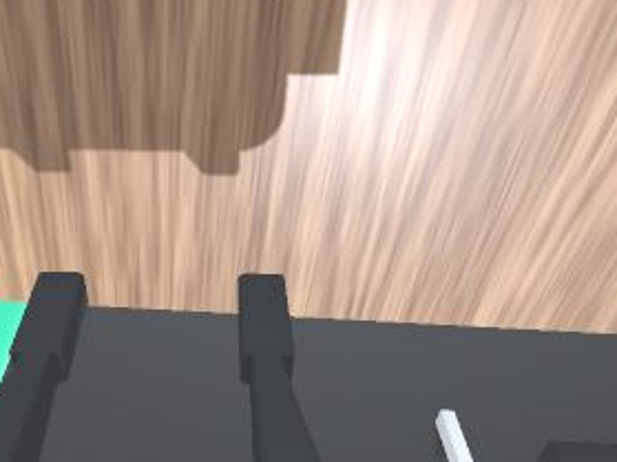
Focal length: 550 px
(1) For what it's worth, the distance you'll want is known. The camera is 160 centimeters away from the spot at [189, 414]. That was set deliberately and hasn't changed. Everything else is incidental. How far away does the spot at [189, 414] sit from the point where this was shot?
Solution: 160 centimeters
